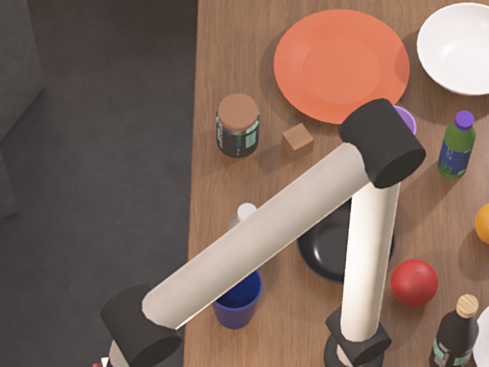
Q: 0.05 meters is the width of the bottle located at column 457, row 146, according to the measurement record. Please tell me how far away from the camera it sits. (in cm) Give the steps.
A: Physical span = 5.0 cm (as stated)
Edges: (442, 140), (472, 148)
Span in pixels = √((472 - 442)² + (148 - 140)²) = 31 px
Focal length ≈ 1460 px
Distance from the camera = focal length · physical span / span in pixels = 1460 · 5.0 / 31 = 235.5 cm
